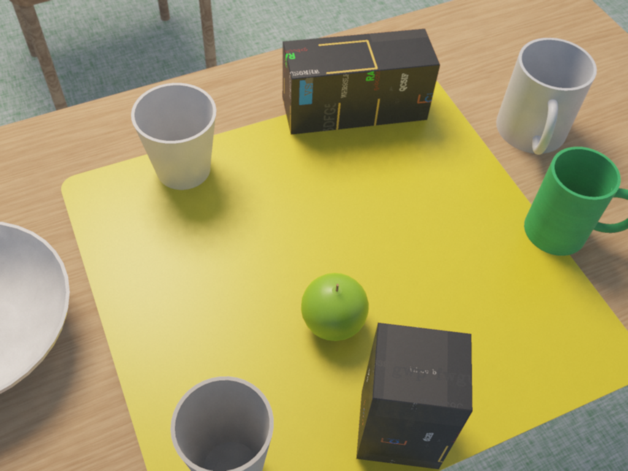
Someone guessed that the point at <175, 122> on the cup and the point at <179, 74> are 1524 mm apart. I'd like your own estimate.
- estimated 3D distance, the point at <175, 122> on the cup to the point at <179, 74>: 1242 mm.
